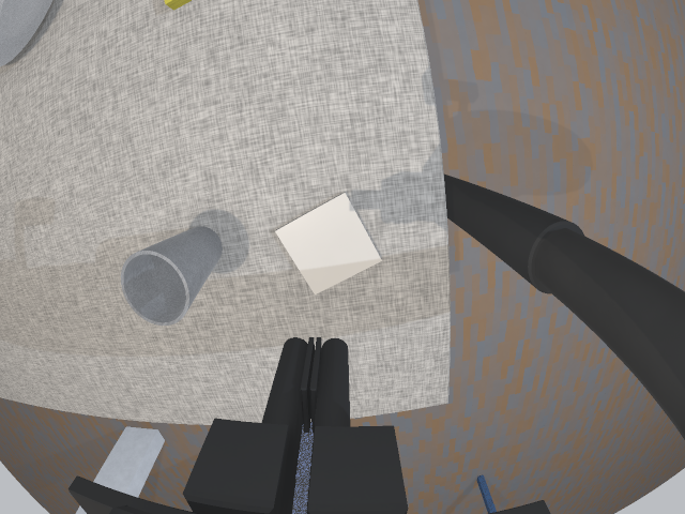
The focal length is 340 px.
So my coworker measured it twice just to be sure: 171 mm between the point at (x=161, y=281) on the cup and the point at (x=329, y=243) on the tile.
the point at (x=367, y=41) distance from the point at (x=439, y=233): 210 mm
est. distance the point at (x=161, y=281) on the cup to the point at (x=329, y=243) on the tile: 171 mm
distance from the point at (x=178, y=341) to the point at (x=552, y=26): 1470 mm
